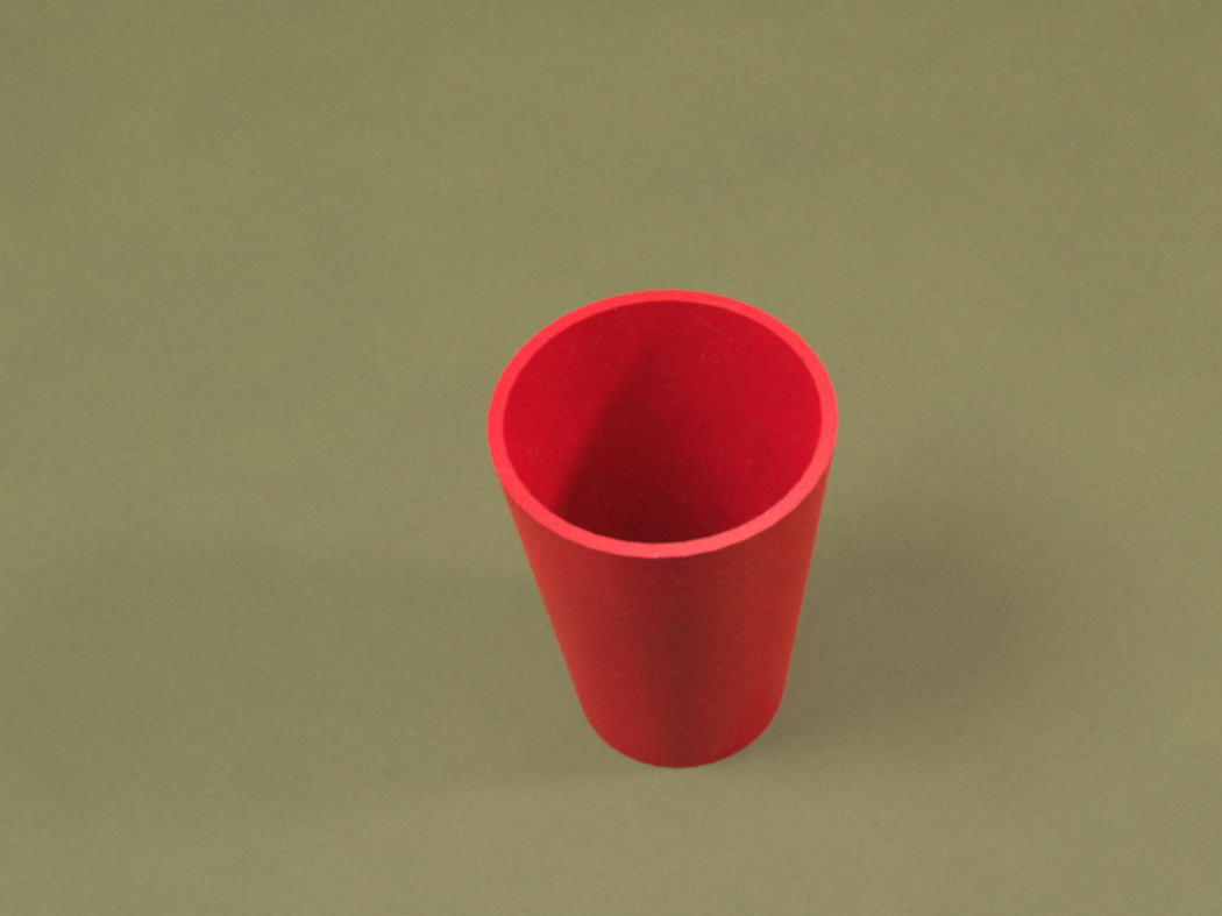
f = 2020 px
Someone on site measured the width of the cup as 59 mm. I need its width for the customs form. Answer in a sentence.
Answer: In reality, the cup is 59 mm wide.
